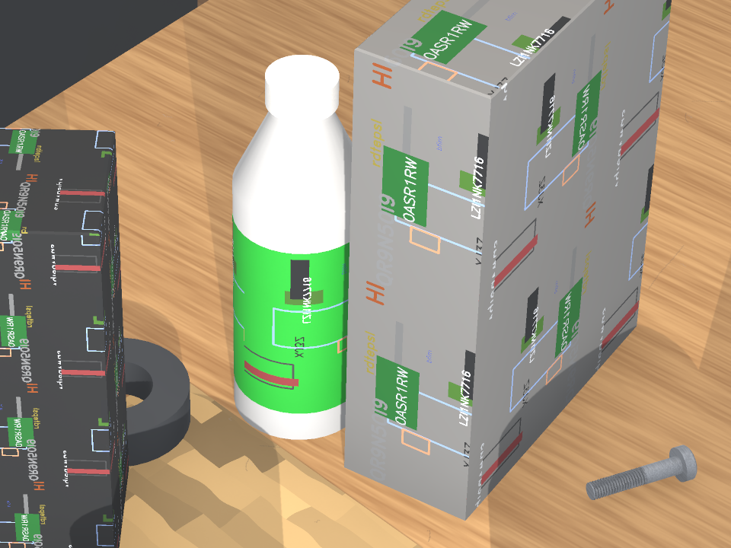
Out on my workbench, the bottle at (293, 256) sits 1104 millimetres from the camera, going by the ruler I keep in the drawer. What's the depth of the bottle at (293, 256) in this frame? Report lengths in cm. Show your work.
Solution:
Distance ≈ 110.4 cm, as given
There's nothing to calculate: the depth is 110.4 cm.
